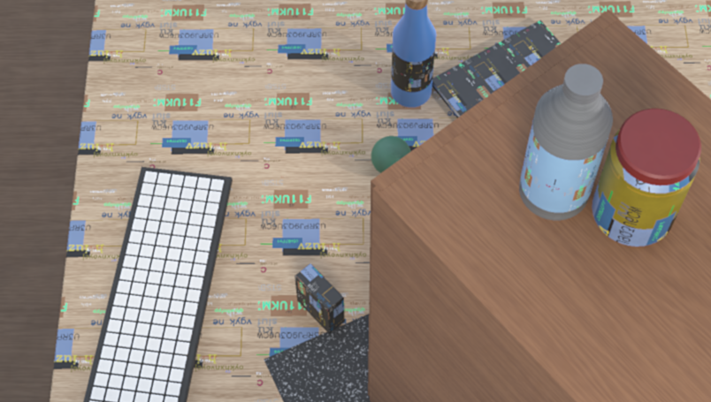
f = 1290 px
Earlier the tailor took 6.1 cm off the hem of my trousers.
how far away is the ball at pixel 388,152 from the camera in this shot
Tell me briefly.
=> 177.9 cm.
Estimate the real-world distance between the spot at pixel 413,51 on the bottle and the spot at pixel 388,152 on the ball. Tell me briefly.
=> About 14.2 cm apart.
